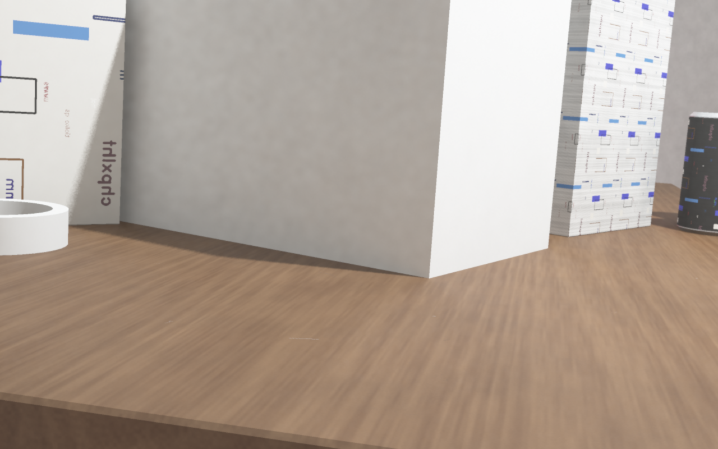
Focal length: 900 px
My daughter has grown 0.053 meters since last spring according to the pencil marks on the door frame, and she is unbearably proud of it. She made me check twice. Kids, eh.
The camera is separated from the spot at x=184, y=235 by 0.688 meters.
